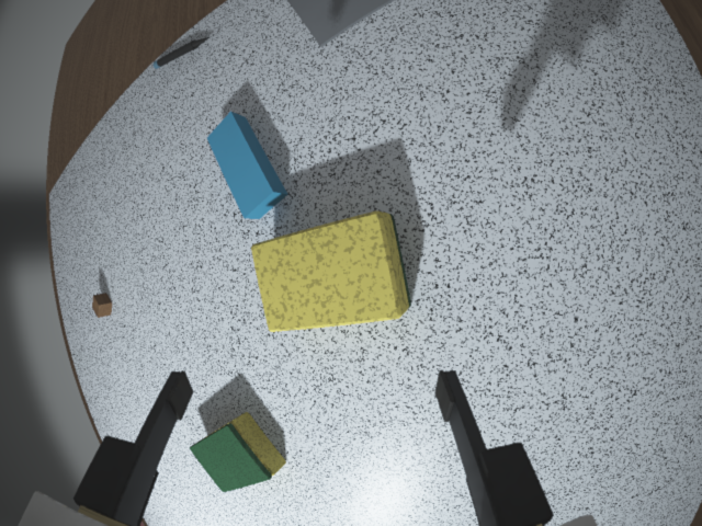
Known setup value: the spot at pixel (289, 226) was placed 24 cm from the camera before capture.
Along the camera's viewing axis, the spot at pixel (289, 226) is 24 cm out.
